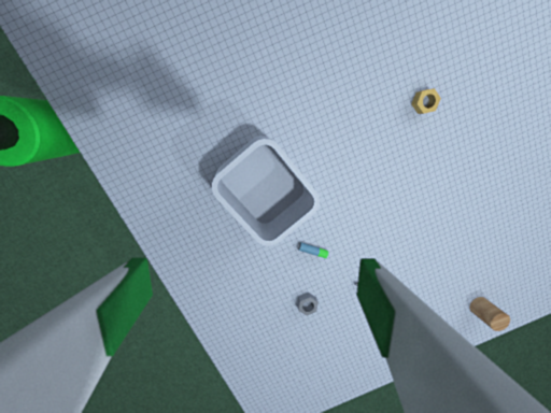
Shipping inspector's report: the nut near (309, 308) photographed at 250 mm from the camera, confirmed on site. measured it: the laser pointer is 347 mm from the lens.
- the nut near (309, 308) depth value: 250 mm
